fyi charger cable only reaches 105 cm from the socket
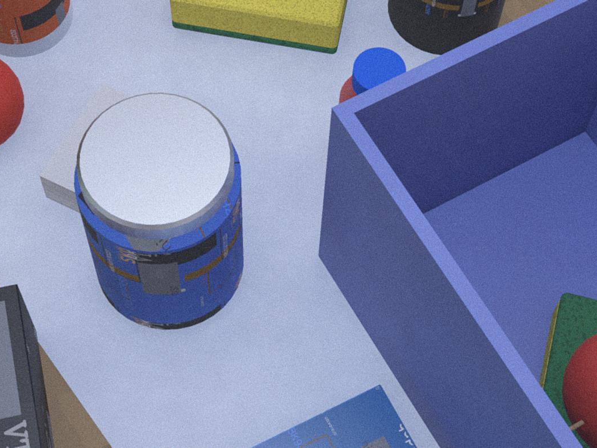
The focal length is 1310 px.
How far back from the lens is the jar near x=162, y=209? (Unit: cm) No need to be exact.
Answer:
Roughly 66 cm.
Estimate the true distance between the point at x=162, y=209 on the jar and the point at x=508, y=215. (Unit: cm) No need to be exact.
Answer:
roughly 25 cm
